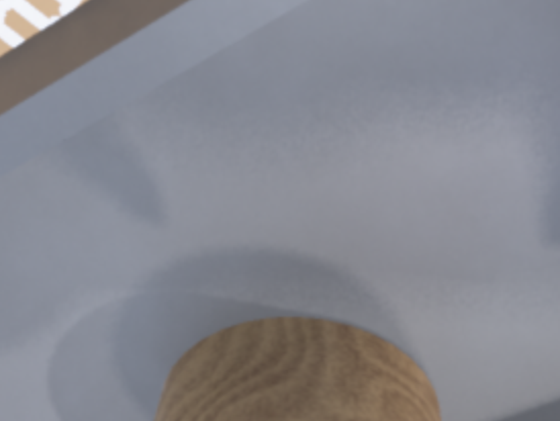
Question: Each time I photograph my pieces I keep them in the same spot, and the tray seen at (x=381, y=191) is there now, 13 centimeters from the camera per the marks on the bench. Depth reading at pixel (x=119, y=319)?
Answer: 15.2 centimeters

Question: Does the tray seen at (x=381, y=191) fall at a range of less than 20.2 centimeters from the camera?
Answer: yes

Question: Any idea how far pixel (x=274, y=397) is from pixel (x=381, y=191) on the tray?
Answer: 3.7 centimeters

